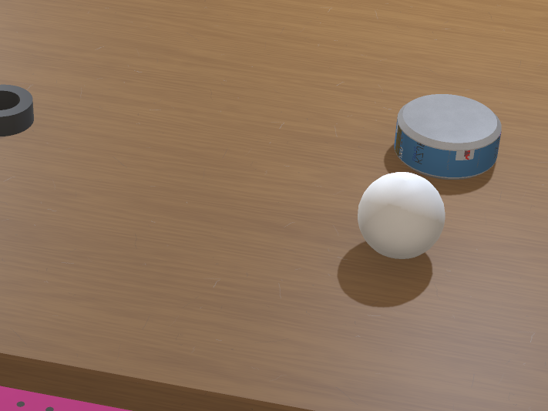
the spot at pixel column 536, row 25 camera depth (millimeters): 1345
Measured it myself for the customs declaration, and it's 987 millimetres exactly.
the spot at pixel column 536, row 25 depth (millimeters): 987
